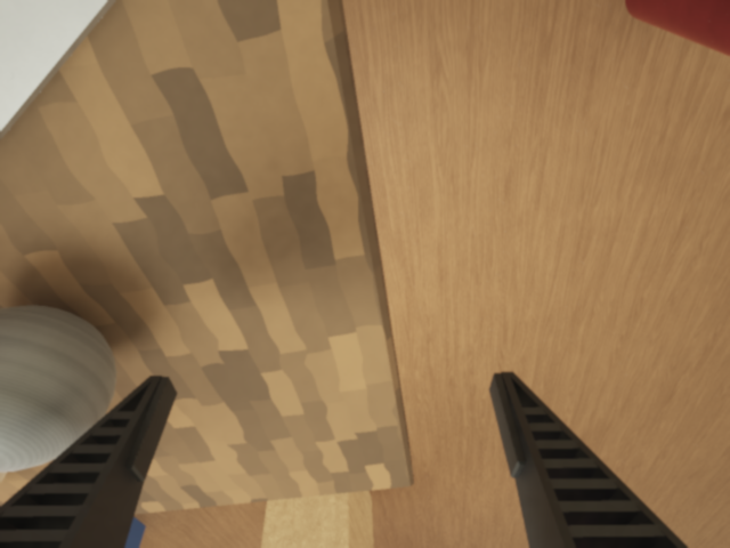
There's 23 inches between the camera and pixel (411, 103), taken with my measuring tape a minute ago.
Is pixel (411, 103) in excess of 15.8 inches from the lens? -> yes
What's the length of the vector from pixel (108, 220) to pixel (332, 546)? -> 38.5 inches
